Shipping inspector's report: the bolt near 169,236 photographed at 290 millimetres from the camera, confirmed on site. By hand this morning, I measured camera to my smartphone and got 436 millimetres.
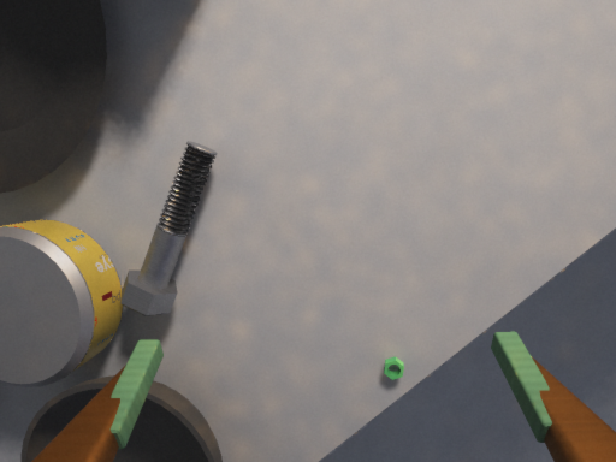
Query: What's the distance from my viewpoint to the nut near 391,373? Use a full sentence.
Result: Along the camera's viewing axis, the nut near 391,373 is 309 millimetres out.
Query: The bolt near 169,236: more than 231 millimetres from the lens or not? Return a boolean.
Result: True
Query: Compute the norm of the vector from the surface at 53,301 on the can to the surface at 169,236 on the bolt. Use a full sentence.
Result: The 3D distance between the surface at 53,301 on the can and the surface at 169,236 on the bolt comes to 88 millimetres.
